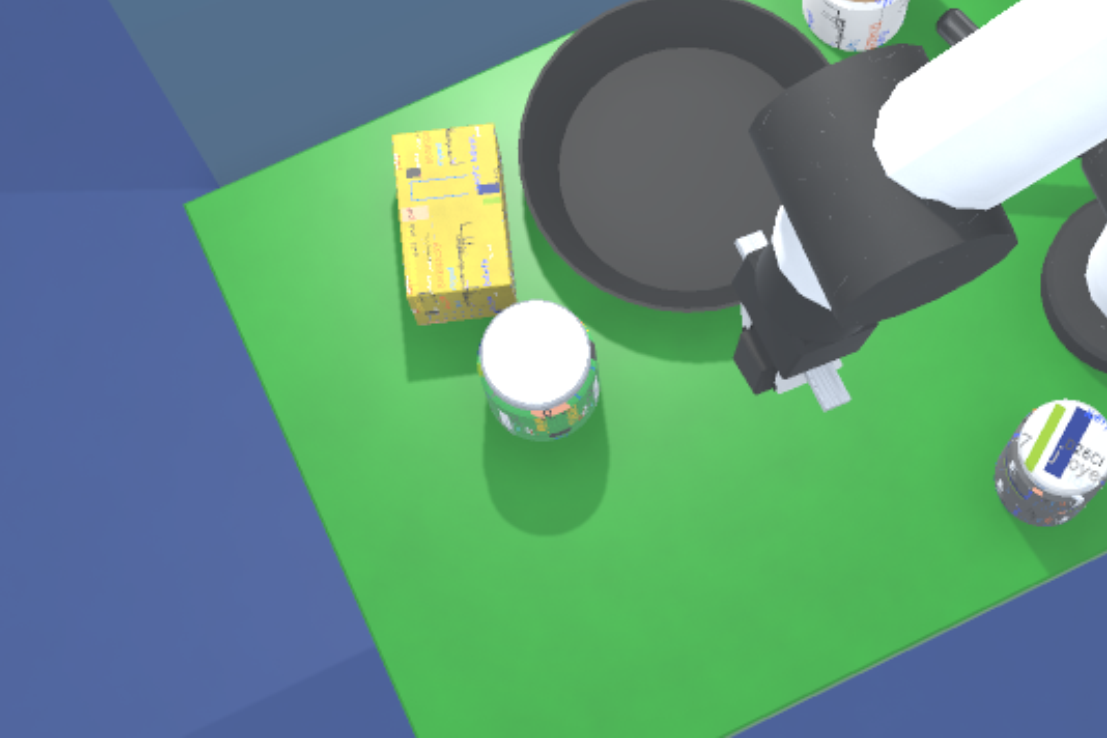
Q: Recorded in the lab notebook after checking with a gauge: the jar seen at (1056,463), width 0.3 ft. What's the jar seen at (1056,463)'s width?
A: 0.3 ft
